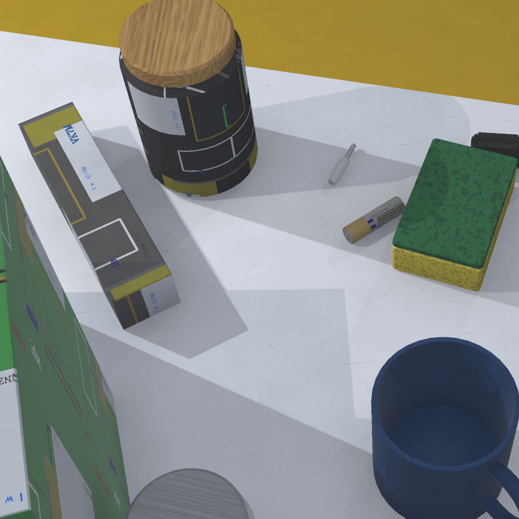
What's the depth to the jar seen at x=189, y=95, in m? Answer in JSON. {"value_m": 0.725}
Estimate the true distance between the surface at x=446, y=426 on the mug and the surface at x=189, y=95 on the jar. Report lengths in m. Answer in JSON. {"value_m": 0.286}
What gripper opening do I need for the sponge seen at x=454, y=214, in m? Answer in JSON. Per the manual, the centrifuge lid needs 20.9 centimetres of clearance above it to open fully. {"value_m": 0.07}
